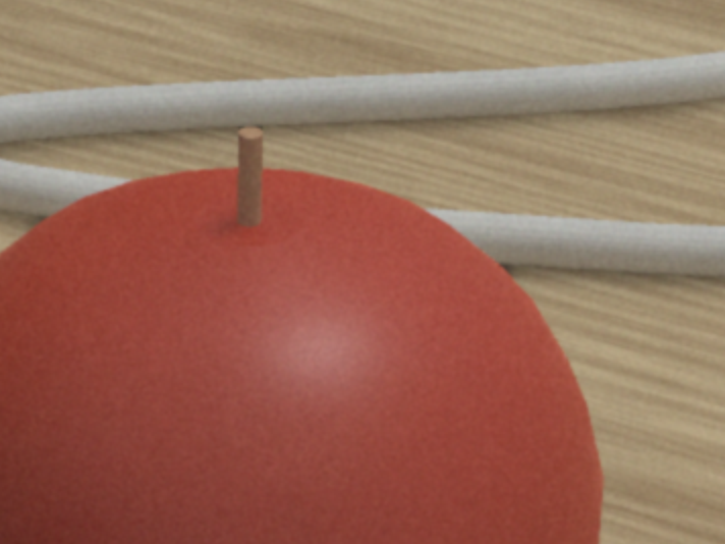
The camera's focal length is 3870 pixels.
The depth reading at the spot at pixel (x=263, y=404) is 38 cm.
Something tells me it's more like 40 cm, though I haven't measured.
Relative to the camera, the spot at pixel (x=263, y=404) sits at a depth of 38 cm.
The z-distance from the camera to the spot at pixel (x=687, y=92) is 58.1 cm.
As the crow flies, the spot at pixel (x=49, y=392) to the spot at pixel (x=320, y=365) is 2.7 cm.
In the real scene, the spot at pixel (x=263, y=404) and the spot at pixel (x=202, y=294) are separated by 1.5 cm, point to point.
